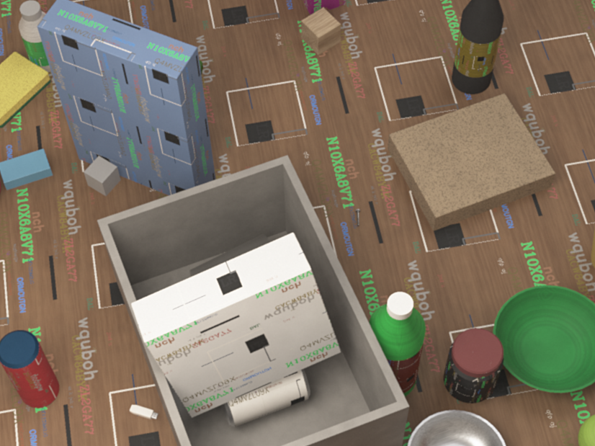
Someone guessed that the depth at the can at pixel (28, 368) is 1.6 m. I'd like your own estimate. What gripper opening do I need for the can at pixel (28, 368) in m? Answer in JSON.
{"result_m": 0.05}
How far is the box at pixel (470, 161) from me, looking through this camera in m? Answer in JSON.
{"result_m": 1.63}
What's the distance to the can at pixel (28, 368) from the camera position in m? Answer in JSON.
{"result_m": 1.4}
